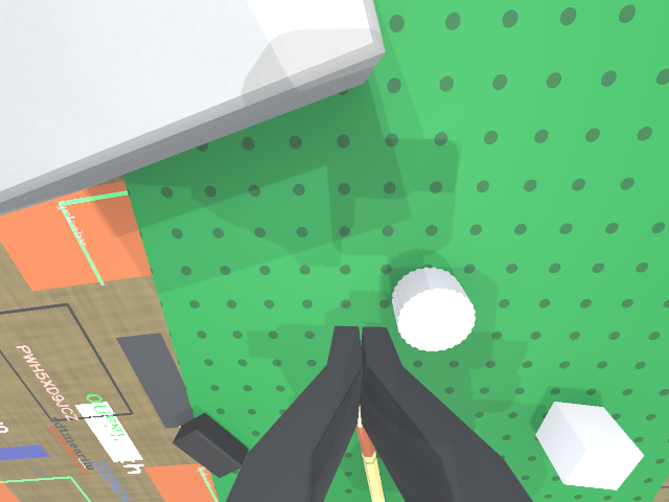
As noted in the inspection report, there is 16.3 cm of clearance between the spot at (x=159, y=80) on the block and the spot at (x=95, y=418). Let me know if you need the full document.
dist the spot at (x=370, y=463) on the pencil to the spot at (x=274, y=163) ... 12.7 cm
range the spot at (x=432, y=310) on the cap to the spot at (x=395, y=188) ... 3.7 cm
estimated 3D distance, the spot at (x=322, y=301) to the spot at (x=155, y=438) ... 10.6 cm
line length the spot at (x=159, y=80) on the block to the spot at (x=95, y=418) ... 16.3 cm
